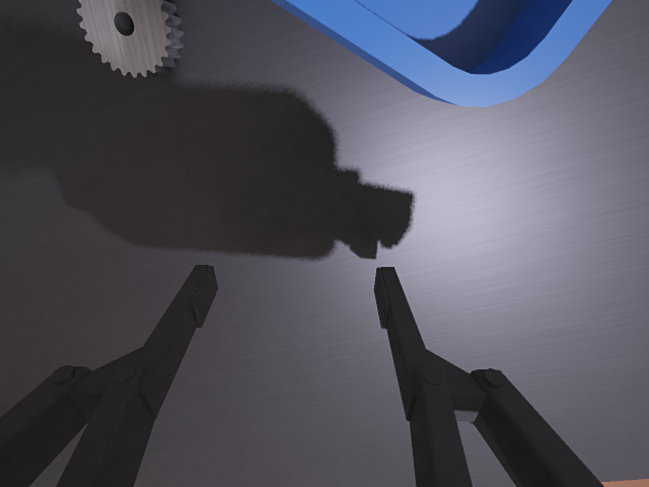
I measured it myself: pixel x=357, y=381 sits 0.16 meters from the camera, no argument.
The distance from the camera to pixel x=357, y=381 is 0.16 meters.
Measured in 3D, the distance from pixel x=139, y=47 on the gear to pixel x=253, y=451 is 0.213 meters.
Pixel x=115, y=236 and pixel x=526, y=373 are 0.193 meters apart.
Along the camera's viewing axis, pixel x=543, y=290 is 0.127 meters out.
